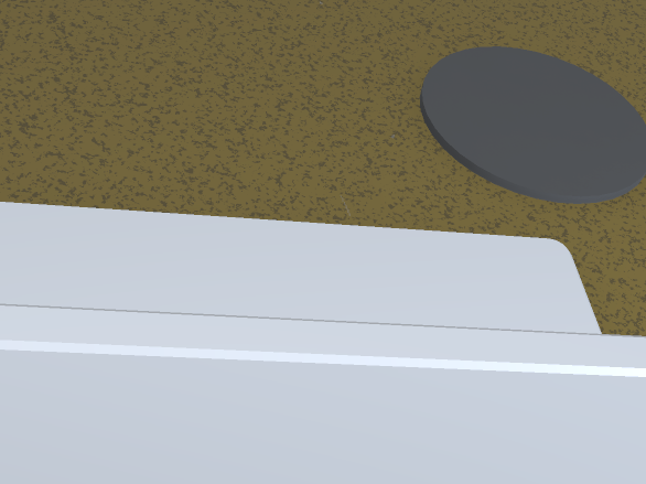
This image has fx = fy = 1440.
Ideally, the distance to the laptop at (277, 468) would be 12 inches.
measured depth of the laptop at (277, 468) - 10 inches
